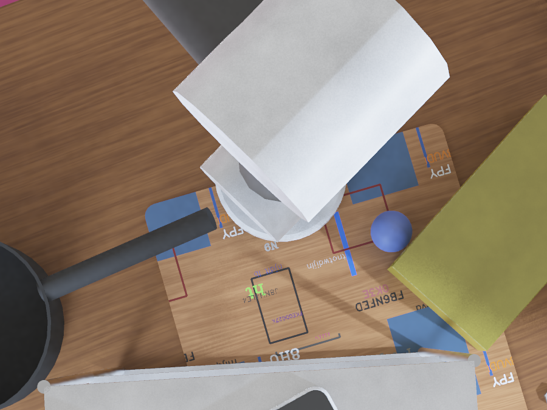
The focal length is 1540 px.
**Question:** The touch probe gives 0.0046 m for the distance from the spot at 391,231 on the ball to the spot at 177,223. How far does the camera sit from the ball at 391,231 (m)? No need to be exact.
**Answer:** About 1.4 m

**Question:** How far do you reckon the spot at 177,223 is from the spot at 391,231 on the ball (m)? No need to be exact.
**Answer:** I think there's been a mix-up: it looks like 0.2 m, not 0.0046 m.

